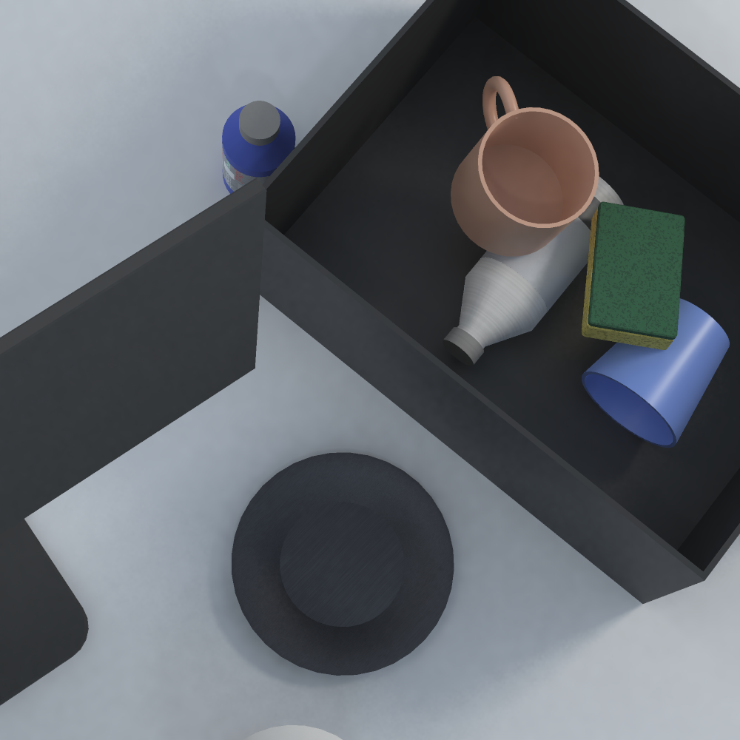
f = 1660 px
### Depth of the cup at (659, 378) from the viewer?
About 121.8 centimeters from the camera.

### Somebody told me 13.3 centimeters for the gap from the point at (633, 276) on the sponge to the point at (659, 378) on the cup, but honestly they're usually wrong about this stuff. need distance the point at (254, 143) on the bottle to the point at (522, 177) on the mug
Roughly 20.5 centimeters in a straight line.

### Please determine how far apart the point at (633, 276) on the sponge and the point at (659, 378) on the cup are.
My estimate is 7.7 centimeters.

